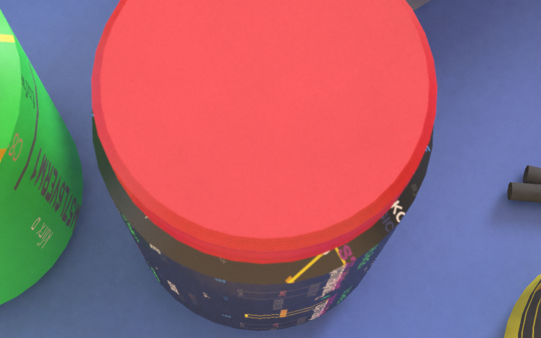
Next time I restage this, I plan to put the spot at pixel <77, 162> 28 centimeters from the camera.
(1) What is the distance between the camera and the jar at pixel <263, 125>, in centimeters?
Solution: 16.9
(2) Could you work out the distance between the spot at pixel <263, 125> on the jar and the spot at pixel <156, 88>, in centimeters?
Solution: 2.1
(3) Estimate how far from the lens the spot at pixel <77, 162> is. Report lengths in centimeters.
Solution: 25.6
